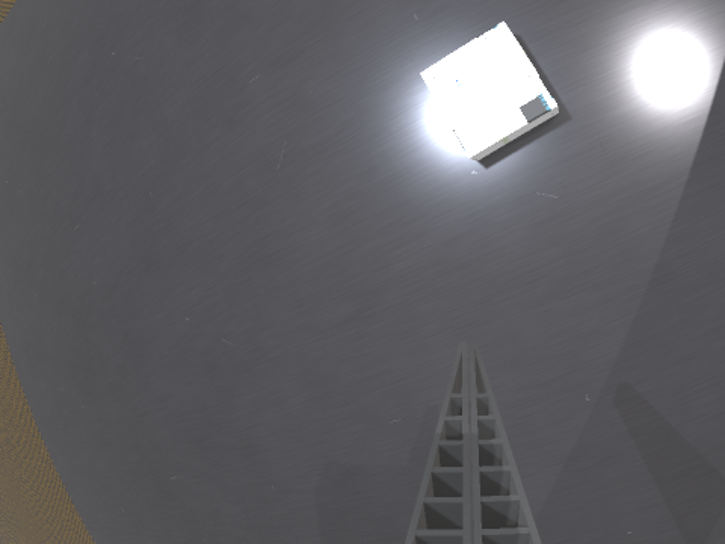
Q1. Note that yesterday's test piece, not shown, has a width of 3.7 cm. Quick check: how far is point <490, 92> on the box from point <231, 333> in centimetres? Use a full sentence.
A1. The distance from point <490, 92> on the box to point <231, 333> is 27.6 centimetres.

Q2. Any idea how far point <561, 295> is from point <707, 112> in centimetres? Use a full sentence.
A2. As the crow flies, point <561, 295> to point <707, 112> is 14.8 centimetres.

